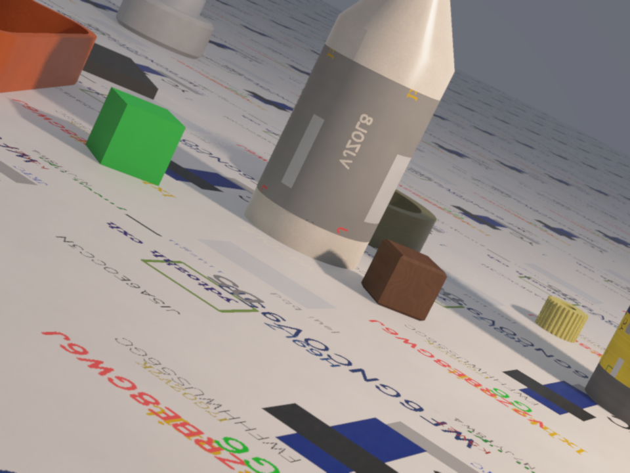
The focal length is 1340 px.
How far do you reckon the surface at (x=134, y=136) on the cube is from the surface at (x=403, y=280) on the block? 14 centimetres
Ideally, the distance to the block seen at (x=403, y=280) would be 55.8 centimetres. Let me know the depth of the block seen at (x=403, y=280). 60.8 centimetres
